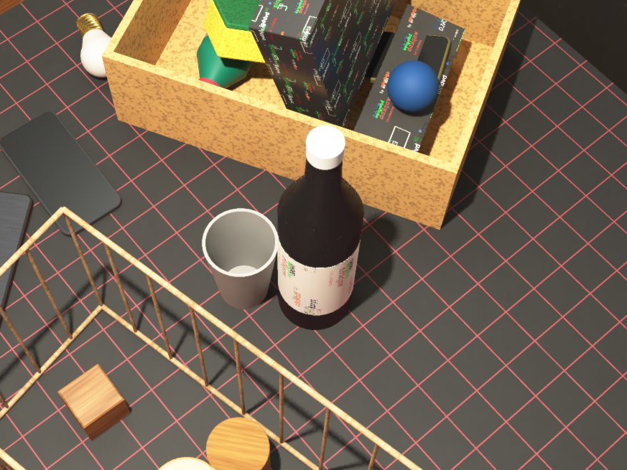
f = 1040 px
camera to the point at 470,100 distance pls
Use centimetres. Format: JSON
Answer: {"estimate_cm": 118.3}
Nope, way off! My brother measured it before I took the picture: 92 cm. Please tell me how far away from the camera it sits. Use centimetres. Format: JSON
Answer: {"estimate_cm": 92}
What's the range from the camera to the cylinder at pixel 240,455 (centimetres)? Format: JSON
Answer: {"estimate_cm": 72.2}
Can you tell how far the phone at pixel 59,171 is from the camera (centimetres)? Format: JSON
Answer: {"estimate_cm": 87.2}
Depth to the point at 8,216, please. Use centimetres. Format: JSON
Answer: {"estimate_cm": 84.8}
